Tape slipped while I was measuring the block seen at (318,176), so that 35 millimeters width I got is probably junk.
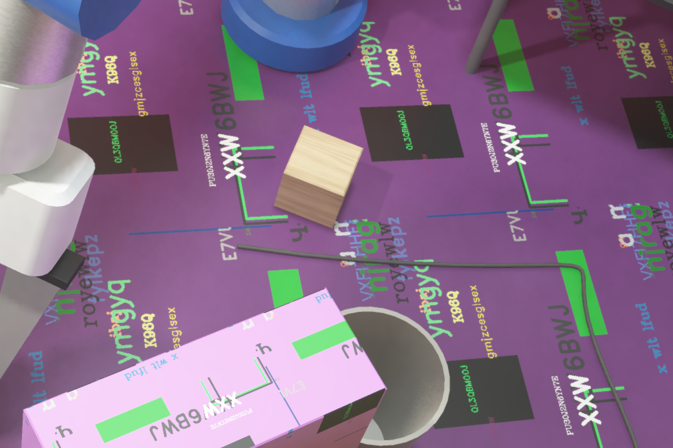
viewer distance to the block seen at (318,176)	982 millimeters.
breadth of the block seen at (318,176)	42 millimeters.
